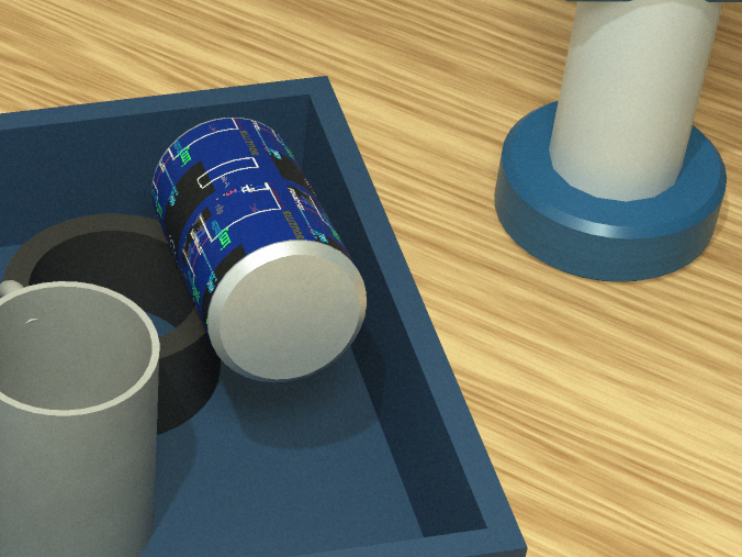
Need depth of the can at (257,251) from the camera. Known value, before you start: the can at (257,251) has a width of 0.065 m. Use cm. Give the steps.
True size ≈ 6.5 cm (as stated)
Opposite edges: (186, 284), (326, 214)
Size in the image = √((326 − 186)² + (284 − 214)²) = 157 px
Focal length ≈ 2180 px
Depth = focal length × true size ÷ size in the image = 2180 × 6.5 ÷ 157 = 90.3 cm
